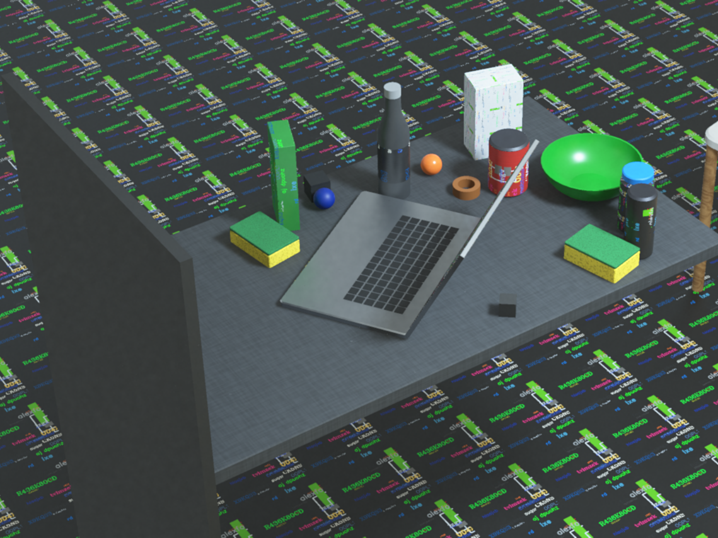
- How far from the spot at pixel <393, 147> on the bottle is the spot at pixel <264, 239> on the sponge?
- ~0.29 m
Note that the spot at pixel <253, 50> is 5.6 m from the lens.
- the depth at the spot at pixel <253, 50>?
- 5.6 m
